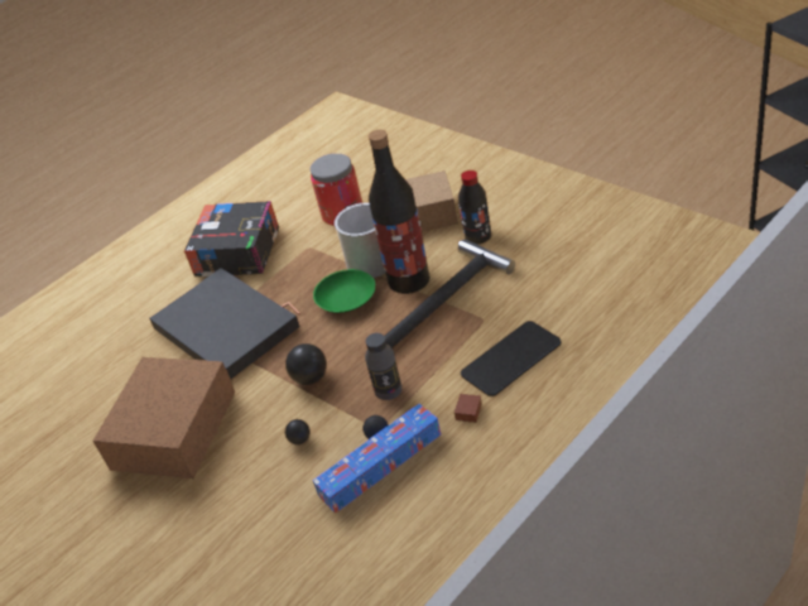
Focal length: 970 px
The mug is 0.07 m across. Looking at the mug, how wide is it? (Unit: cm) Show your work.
True size = 7.0 cm (given)
There's nothing to calculate: the width is 7.0 cm.
